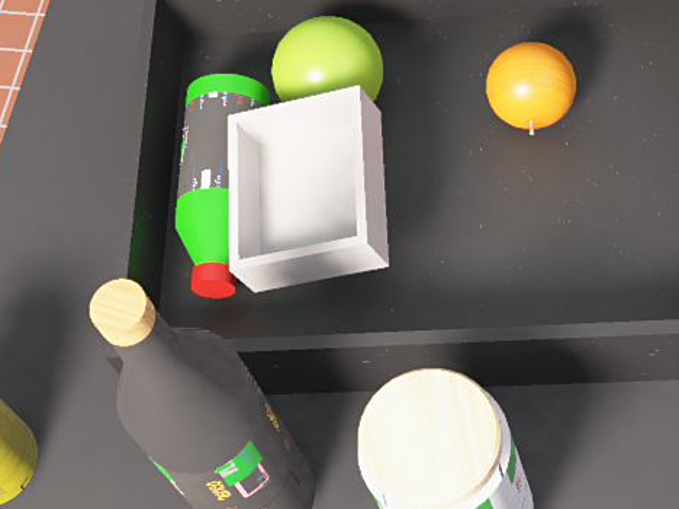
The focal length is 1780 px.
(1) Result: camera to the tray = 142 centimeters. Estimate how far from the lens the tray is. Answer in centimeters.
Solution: The depth is 142 centimeters.
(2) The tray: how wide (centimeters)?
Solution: 12 centimeters
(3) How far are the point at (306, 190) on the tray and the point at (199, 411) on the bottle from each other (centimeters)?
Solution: It comes to 30.8 centimeters.
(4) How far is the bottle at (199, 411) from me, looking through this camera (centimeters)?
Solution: 115.4 centimeters.
